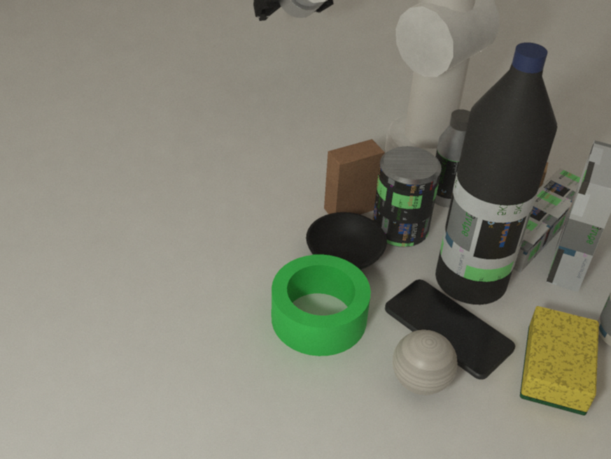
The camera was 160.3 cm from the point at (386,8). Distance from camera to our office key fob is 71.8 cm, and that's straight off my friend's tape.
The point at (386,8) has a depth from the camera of 160.3 cm.
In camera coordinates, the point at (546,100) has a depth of 81.5 cm.
